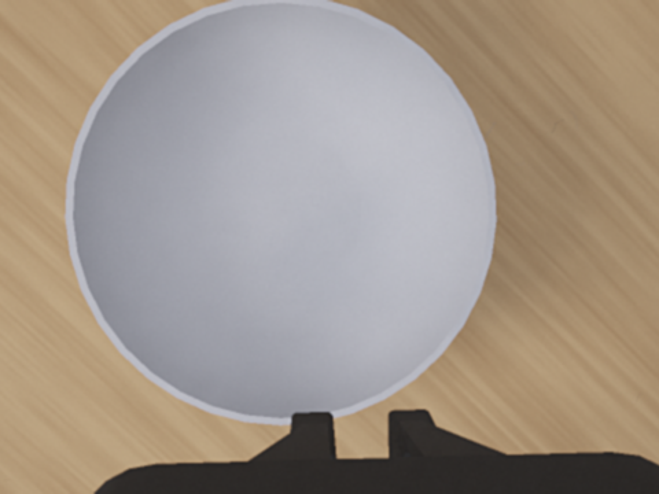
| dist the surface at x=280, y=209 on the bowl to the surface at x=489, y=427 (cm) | 15 |
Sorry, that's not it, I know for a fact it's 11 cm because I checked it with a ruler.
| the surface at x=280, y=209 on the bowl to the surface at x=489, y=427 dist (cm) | 11 |
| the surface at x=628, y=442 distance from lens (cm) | 23 |
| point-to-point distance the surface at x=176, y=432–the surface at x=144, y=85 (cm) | 12 |
